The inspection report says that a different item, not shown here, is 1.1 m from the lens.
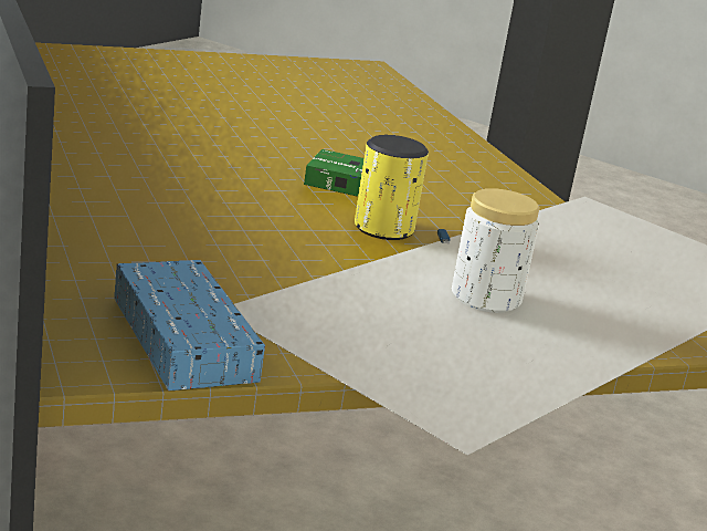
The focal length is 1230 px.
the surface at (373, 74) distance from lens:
2.181 m
